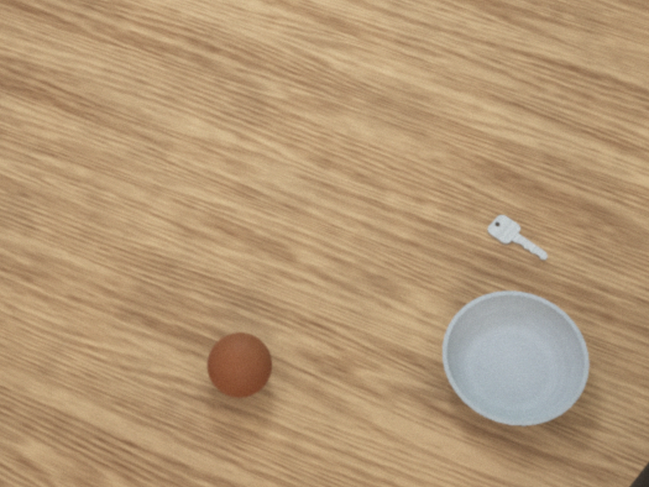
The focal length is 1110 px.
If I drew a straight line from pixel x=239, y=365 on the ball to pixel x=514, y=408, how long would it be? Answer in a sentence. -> From pixel x=239, y=365 on the ball to pixel x=514, y=408 it is 184 mm.
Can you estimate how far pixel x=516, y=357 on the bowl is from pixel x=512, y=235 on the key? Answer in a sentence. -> Measured in 3D, the distance from pixel x=512, y=235 on the key to pixel x=516, y=357 on the bowl is 96 mm.
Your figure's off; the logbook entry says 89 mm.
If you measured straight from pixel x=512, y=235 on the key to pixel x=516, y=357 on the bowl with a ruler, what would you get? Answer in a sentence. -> The direct distance between pixel x=512, y=235 on the key and pixel x=516, y=357 on the bowl works out to 89 mm.
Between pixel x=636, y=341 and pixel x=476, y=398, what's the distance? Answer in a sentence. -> Taking depth into account, pixel x=636, y=341 and pixel x=476, y=398 are 114 mm apart.
